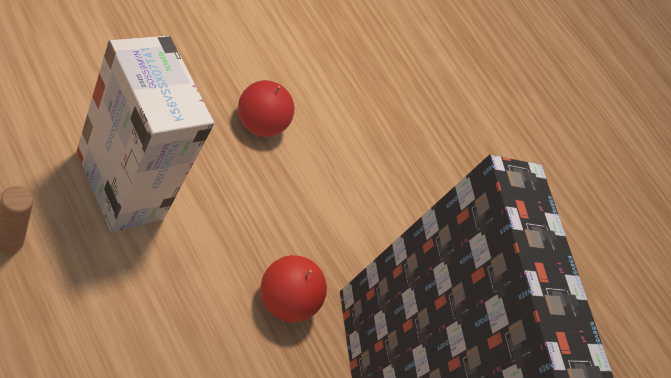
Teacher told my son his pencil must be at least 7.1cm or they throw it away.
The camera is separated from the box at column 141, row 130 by 56cm.
